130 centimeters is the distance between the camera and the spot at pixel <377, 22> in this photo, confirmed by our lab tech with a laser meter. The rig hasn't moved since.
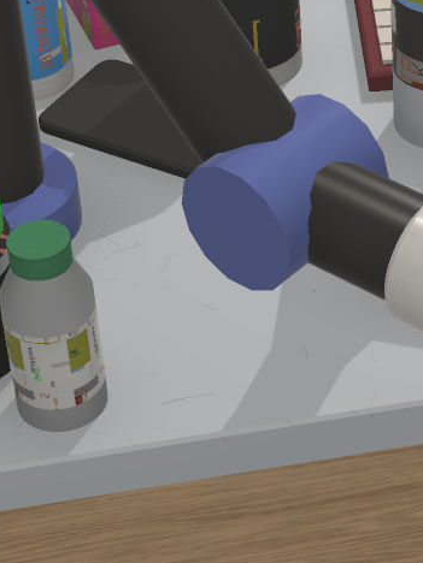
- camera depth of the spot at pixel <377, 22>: 130 centimeters
